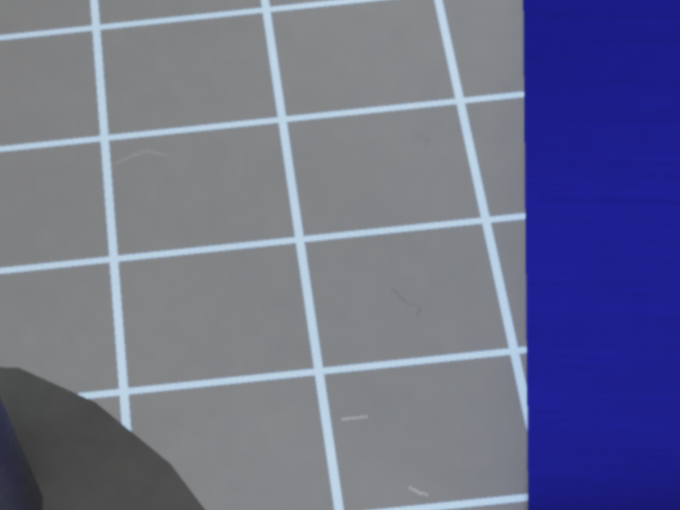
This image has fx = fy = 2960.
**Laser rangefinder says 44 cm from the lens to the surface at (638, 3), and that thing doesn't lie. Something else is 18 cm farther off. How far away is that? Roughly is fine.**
That comes to 62 cm.

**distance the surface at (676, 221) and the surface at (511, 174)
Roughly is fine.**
Straight line: 16 cm.

